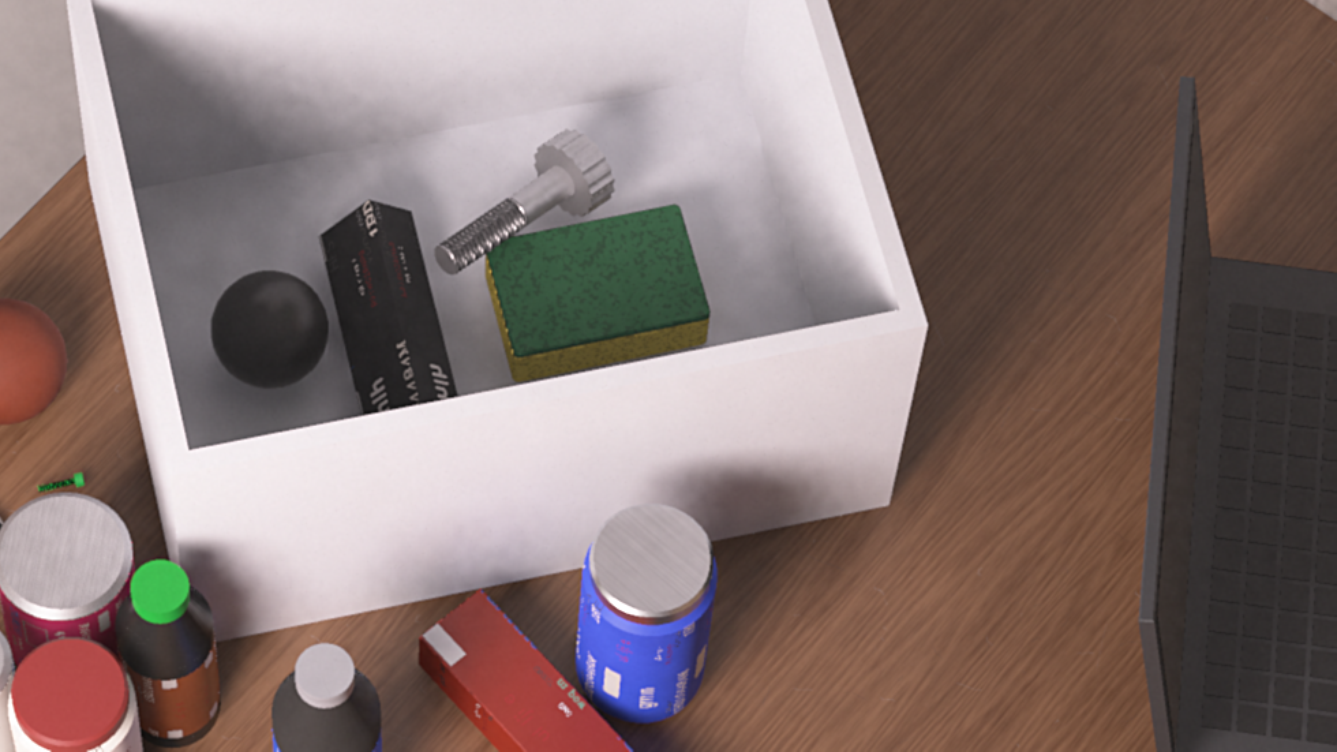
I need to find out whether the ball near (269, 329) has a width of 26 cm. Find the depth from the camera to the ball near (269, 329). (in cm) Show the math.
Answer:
Real size ≈ 6.6 cm
Edges: (210, 329), (328, 329)
Apparent size = 328 - 210 = 118 px
Focal length ≈ 4560 px
Depth = focal length * real size / apparent size = 4560 * 6.6 / 118 = 255.1 cm
